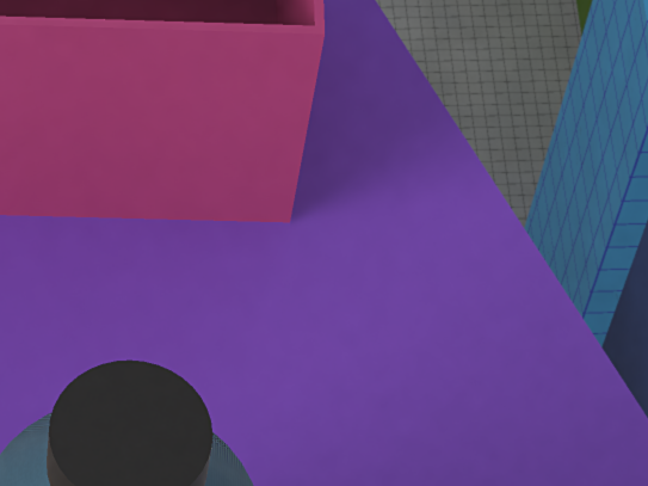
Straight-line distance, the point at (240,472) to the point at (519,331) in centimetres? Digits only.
14.6
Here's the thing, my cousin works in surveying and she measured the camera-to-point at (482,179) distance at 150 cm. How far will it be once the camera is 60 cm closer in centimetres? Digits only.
90
